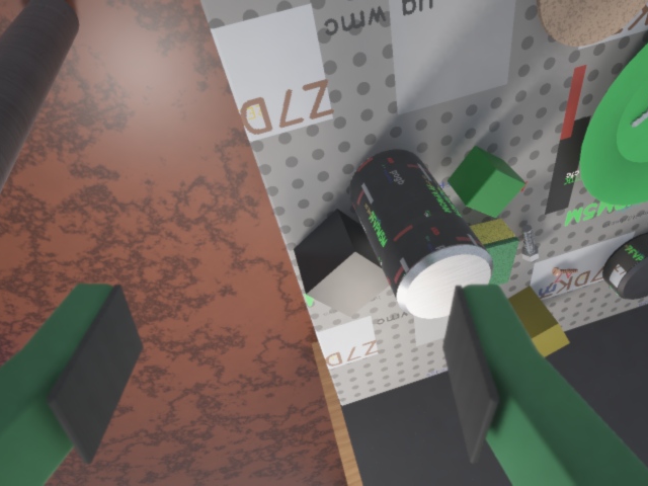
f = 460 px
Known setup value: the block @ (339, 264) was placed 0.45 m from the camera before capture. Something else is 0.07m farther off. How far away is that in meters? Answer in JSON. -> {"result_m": 0.52}
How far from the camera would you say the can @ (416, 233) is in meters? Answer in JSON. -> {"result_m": 0.365}
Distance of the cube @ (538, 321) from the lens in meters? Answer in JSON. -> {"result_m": 0.642}
